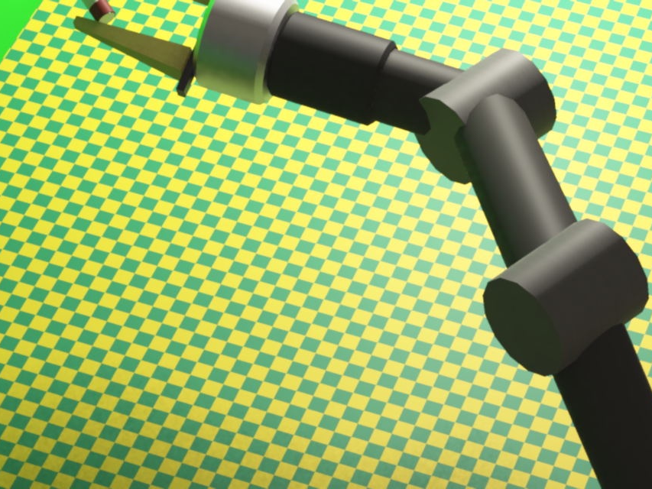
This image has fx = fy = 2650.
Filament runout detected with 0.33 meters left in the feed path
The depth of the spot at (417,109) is 1.7 meters.
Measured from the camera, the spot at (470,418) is 1.8 meters away.
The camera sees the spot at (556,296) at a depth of 1.5 meters.
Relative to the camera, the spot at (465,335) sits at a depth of 1.9 meters.
